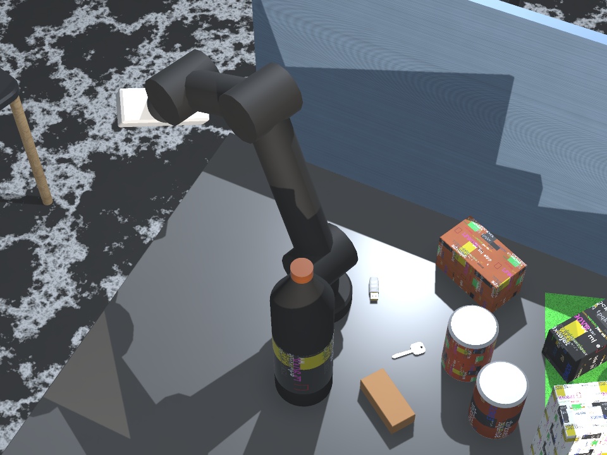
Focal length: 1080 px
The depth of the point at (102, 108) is 10.6 ft.
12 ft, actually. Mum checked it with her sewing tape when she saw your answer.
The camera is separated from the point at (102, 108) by 12 ft.
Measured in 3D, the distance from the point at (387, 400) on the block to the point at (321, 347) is 0.6 ft.
